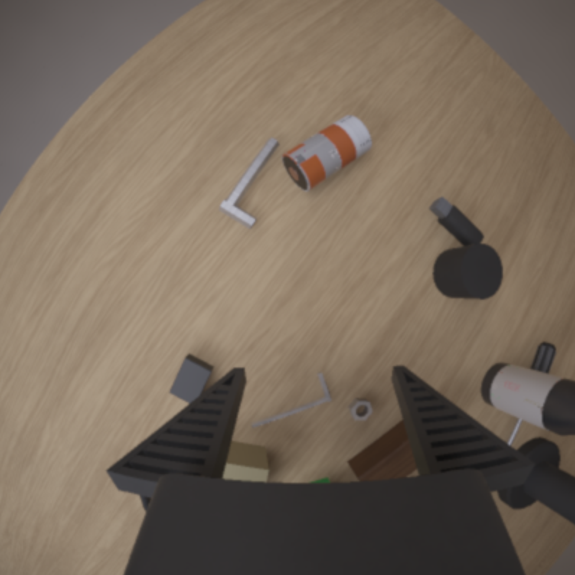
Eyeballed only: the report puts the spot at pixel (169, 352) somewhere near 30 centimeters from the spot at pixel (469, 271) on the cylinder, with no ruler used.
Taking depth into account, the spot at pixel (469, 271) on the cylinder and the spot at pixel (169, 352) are 23 centimeters apart.
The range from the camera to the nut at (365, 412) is 25 centimeters.
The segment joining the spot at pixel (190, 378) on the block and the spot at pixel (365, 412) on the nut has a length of 14 centimeters.
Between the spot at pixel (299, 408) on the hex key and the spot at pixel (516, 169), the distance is 31 centimeters.
